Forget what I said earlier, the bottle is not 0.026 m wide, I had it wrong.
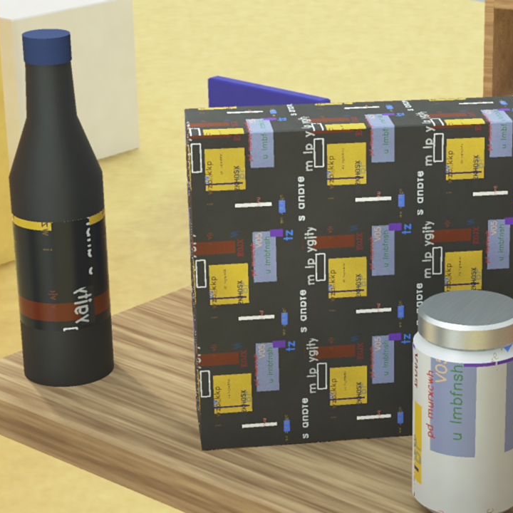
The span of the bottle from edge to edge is 0.059 m.
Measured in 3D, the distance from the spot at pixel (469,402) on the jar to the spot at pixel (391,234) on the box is 0.133 m.
